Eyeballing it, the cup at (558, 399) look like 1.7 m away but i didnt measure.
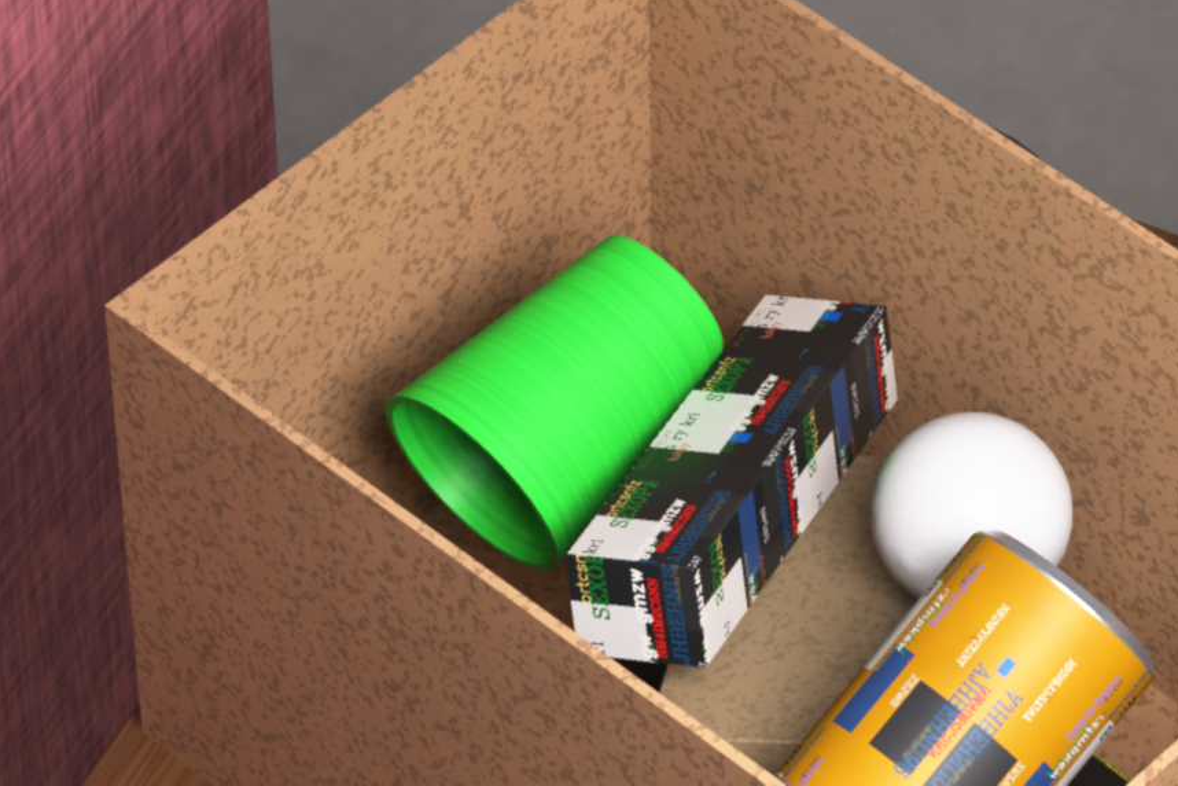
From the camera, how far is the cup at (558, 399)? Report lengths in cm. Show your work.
Real span ~ 11.7 cm
Edge pixels: (447, 508), (680, 275)
Span in pixels = sqrt((680 - 447)**2 + (508 - 275)**2) = 330 px
Focal length ~ 6860 px
Depth = focal length * real span / span in pixels = 6860 * 11.7 / 330 = 243.2 cm
